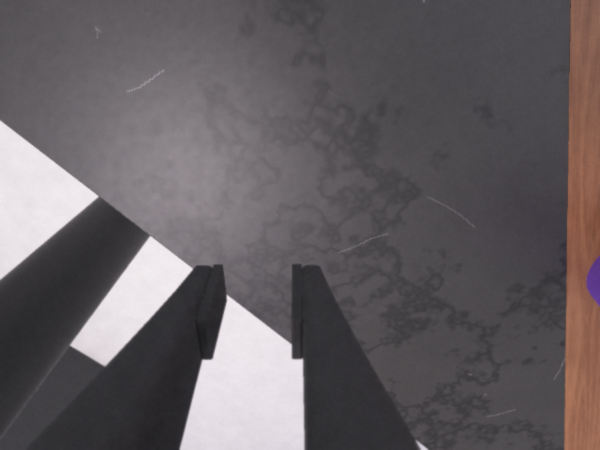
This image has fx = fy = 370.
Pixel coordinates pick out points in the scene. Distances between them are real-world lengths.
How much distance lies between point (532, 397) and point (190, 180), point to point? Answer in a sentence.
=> The segment joining point (532, 397) and point (190, 180) has a length of 10.1 inches.
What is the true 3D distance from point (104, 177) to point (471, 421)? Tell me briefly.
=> From point (104, 177) to point (471, 421) it is 11 inches.
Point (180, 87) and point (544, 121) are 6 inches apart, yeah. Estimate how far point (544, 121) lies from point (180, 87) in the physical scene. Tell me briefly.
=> Straight-line distance, point (180, 87) to point (544, 121): 6 inches.
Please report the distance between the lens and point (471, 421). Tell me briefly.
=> The scene depth at point (471, 421) is 10.1 inches.
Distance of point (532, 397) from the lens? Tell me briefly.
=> The distance between the lens and point (532, 397) is 9.5 inches.
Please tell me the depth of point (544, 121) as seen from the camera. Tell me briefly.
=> The range from the camera to point (544, 121) is 6.2 inches.
